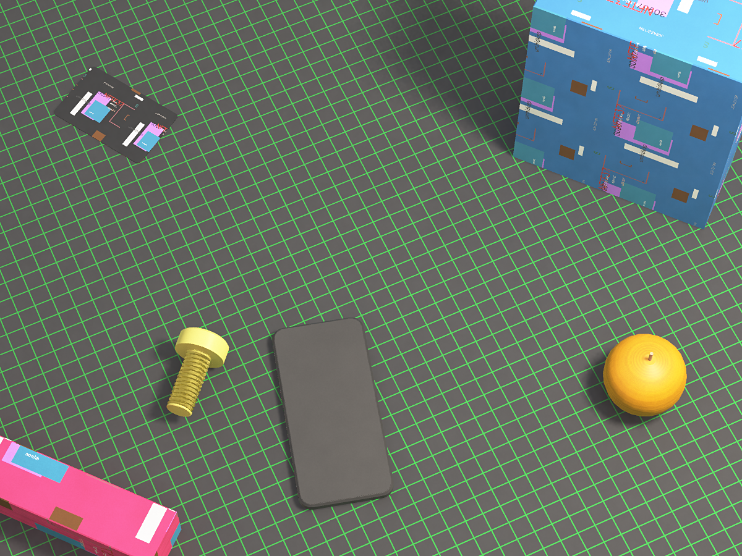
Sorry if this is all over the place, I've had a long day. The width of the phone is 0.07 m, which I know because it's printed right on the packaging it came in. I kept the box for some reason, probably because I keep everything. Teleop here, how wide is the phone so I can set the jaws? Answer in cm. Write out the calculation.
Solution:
Actual span = 7.0 cm (given)
Answer: 7.0 cm
